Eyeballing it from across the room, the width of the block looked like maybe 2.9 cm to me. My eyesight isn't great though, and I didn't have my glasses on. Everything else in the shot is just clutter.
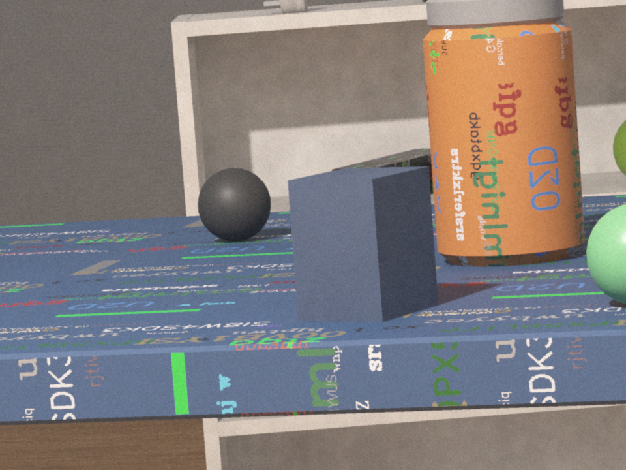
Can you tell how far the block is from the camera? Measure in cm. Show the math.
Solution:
Real size ≈ 6.2 cm
Opposite edges: (293, 250), (433, 240)
Apparent size = sqrt((433 - 293)^2 + (250 - 240)^2) = 140 px
Focal length ≈ 2840 px
Distance = focal length * real size / apparent size = 2840 * 6.2 / 140 = 125.8 cm
